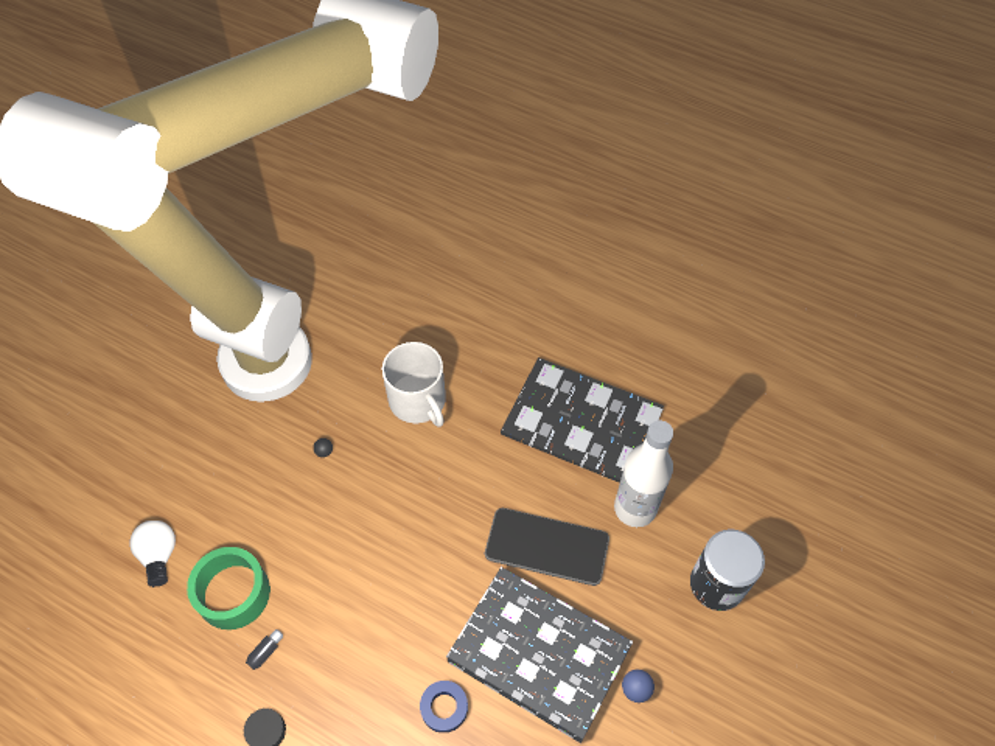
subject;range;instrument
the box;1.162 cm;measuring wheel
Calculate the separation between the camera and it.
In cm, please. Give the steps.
1.162 cm can't be right, so I'll go by the picture.
Real size ≈ 19.2 cm
Endpoints: (471, 615), (606, 692)
Size in pixels = sqrt((606 - 471)^2 + (692 - 615)^2) = 155 px
Focal length ≈ 930 px
Depth = focal length * real size / size in pixels = 930 * 19.2 / 155 = 115.2 cm
